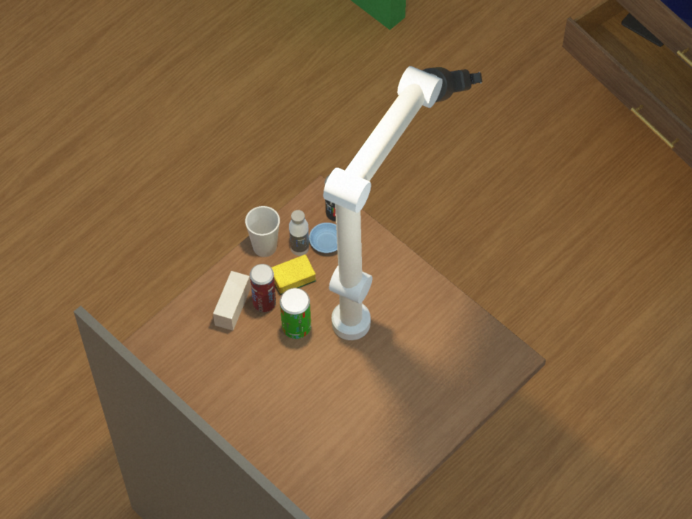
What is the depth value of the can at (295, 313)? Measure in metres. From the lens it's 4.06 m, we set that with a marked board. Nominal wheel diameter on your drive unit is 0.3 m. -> 4.06 m.
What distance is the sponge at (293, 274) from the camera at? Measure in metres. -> 4.22 m.
